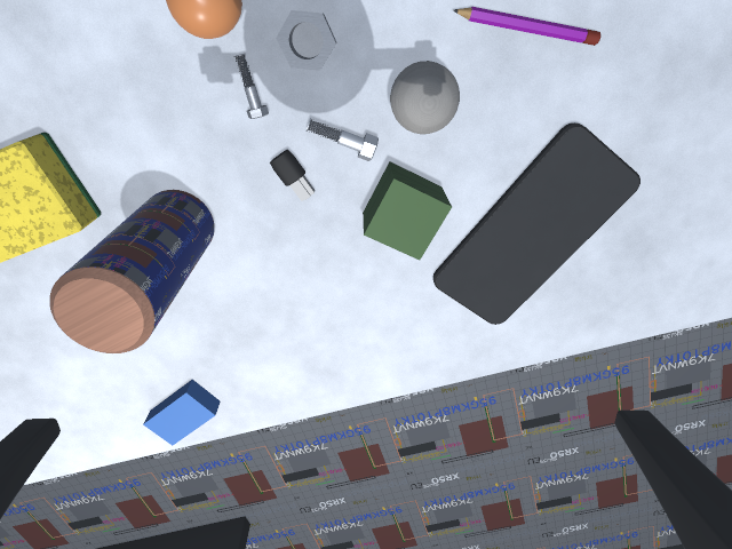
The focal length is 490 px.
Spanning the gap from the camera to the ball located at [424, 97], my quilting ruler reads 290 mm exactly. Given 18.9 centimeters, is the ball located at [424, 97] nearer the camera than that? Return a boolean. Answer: false
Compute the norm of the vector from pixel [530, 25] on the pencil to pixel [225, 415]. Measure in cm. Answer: 39.8 centimeters
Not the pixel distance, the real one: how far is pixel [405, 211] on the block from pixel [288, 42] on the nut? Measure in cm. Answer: 12.5 centimeters
